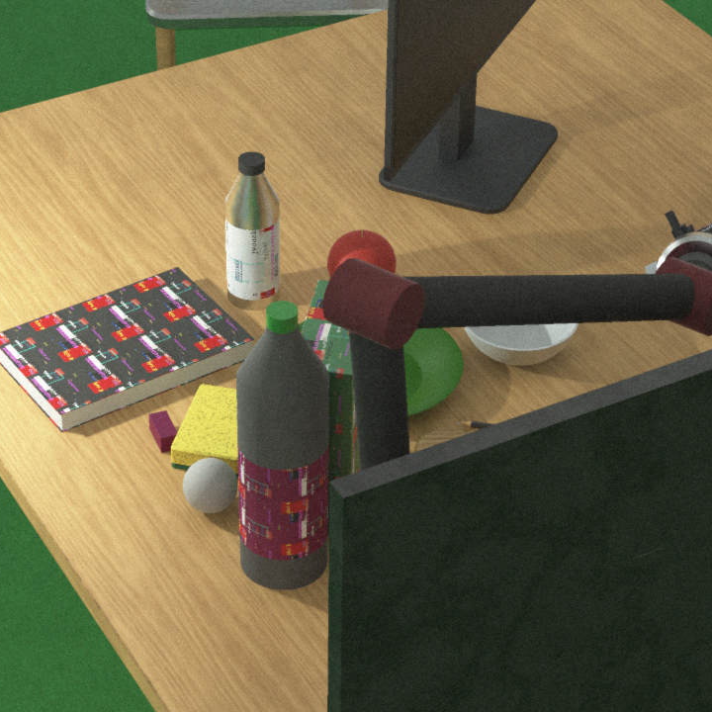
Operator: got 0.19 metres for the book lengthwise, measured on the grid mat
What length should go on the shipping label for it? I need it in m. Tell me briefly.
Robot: 0.19 metres end to end.
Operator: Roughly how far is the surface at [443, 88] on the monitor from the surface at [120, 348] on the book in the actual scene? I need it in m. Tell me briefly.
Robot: I get 0.39 metres.
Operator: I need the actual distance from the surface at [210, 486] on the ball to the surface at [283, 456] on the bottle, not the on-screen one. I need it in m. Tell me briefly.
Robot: 0.14 metres
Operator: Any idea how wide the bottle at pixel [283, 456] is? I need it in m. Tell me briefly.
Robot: 0.06 metres wide.
